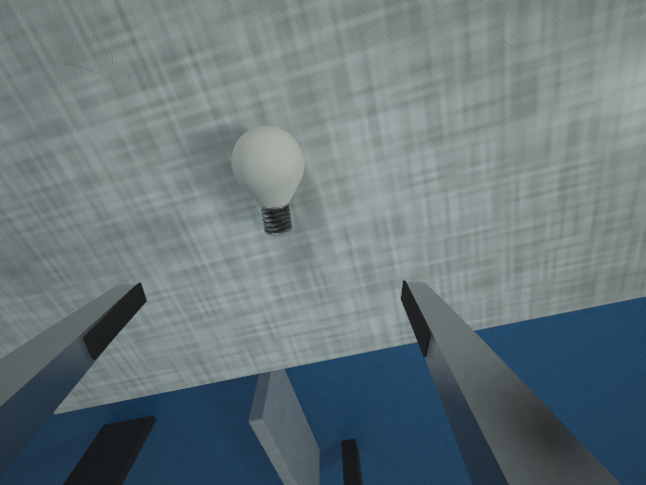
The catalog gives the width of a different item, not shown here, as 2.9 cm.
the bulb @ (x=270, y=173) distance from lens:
14.3 cm
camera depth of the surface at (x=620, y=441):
176.4 cm
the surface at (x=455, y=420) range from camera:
7.1 cm
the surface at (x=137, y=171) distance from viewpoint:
18 cm
